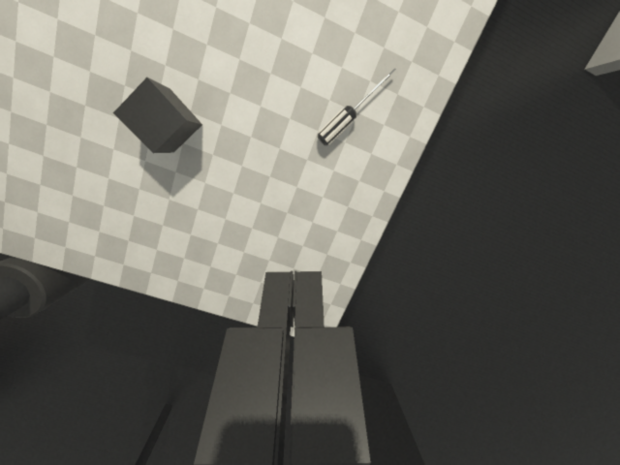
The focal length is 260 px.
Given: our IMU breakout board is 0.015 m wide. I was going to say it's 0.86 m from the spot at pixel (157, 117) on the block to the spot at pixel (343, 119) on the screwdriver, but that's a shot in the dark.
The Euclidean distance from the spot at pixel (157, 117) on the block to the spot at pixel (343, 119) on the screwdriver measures 0.217 m.
